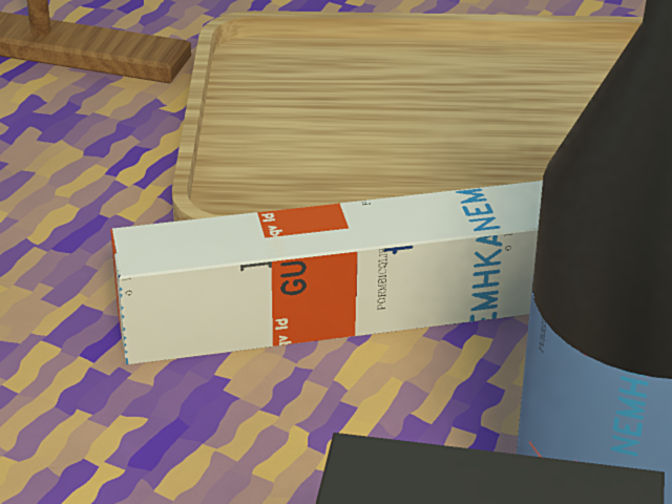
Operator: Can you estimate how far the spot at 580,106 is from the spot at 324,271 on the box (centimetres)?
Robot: Around 23 centimeters, point to point.
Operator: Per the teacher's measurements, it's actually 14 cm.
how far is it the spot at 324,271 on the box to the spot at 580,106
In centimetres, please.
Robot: The answer is 14 centimeters.
